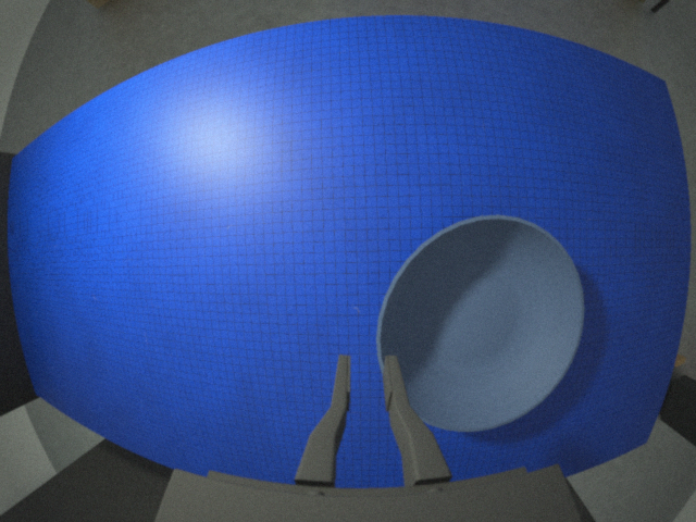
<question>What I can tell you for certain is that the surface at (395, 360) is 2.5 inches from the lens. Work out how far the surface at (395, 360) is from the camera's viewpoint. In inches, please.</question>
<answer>2.5 inches.</answer>
